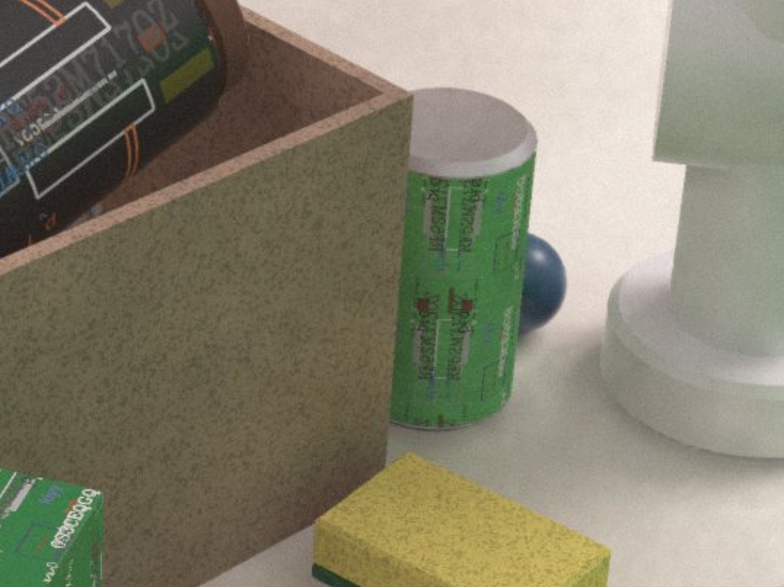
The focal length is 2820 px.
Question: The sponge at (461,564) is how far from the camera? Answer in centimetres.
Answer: 99.3 centimeters or so.

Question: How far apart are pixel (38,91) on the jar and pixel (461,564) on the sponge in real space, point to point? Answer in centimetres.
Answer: About 22.7 centimeters, straight-line.

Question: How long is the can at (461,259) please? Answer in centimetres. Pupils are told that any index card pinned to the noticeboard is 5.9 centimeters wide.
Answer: Probably 13.1 centimeters.

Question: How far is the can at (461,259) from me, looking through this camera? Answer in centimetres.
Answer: It's about 106.2 centimeters away.

